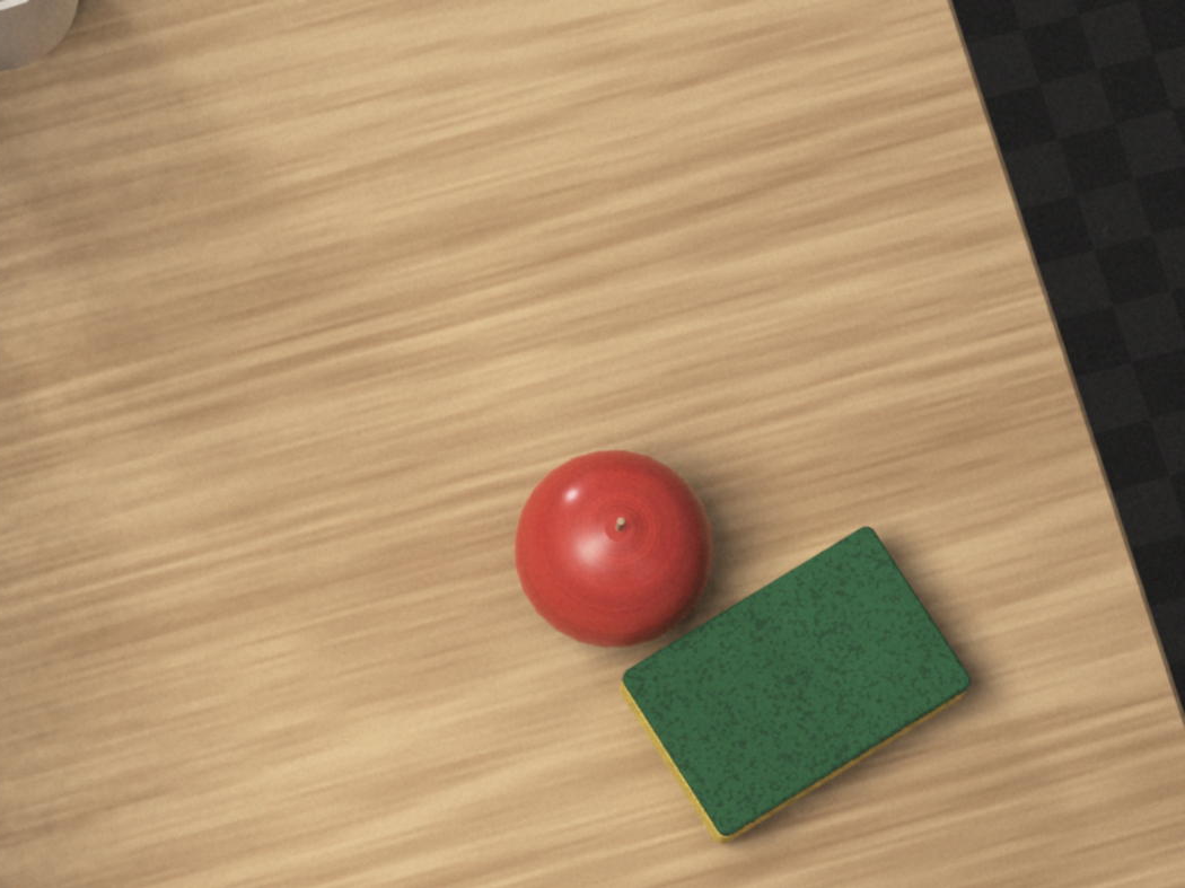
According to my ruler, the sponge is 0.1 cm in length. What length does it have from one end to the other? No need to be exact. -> About 0.1 m, going by the photo. Is 0.1 cm a typo?
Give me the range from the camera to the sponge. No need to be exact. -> Around 1.6 m.
